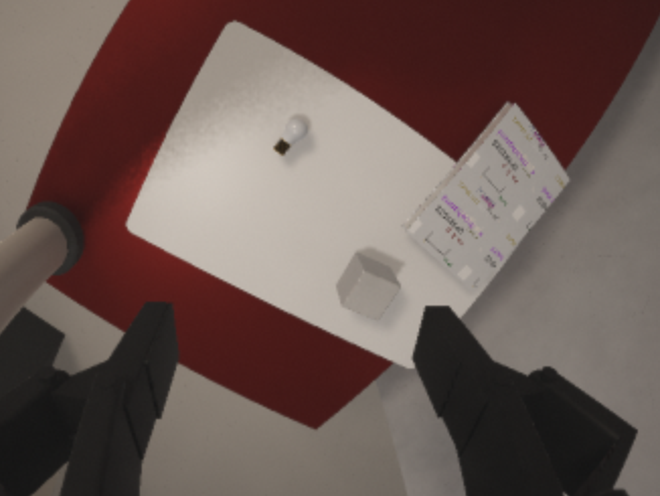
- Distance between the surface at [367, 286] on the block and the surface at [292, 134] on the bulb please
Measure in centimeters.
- My estimate is 17.1 centimeters.
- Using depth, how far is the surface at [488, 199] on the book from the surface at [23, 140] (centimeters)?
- 132.9 centimeters or so.
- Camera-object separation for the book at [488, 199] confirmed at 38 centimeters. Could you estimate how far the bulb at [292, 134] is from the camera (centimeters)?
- 32.4 centimeters.
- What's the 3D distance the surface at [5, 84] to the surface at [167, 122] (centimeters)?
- 100.4 centimeters
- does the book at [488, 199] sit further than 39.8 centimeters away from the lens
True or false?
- false
